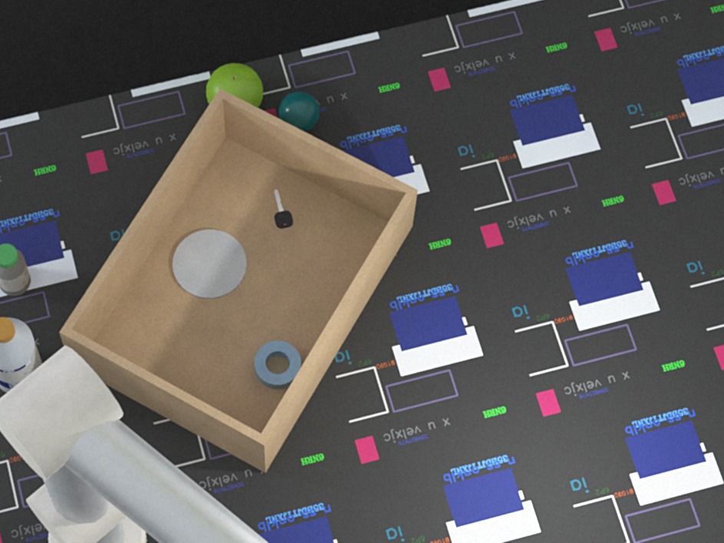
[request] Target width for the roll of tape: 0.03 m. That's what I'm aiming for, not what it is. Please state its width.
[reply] 0.06 m
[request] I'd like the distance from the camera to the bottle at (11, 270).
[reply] It's 2.53 m away.
